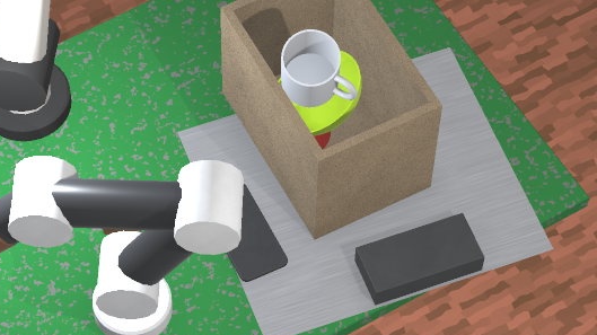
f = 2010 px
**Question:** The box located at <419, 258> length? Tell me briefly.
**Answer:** Roughly 0.18 meters at its longest.

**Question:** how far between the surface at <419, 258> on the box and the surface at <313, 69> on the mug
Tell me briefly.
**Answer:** Roughly 0.32 meters in a straight line.

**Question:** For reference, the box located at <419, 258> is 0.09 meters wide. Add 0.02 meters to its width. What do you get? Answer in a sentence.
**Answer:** That comes to 0.11 meters.

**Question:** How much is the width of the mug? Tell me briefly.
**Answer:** 0.1 meters

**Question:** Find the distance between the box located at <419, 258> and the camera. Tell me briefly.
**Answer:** 2.99 meters.

